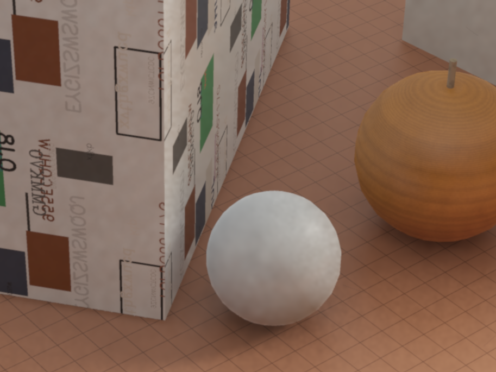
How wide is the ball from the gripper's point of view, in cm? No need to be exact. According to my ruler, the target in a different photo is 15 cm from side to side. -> About 4 cm.
